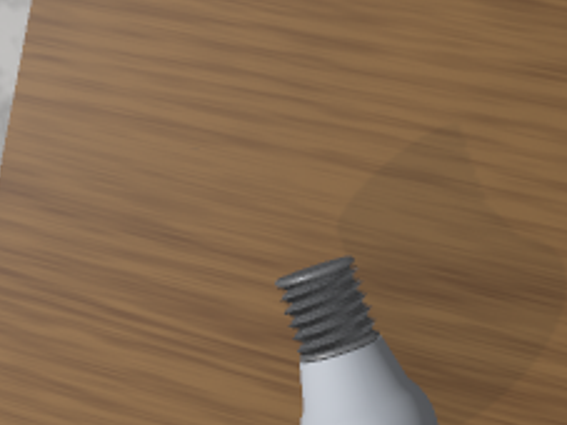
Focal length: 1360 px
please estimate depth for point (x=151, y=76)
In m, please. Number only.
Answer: 0.442
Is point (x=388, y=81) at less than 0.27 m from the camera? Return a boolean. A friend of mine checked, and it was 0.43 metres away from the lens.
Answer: False
